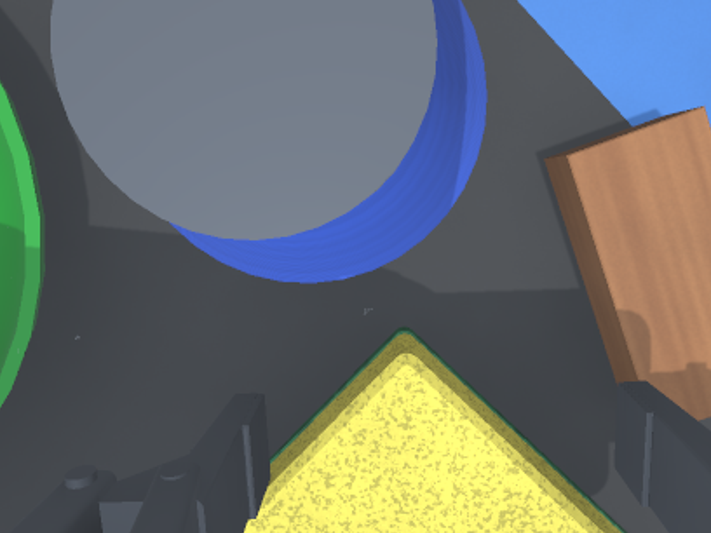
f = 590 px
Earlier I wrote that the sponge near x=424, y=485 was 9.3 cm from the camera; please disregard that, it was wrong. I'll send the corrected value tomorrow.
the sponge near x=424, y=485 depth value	12.9 cm
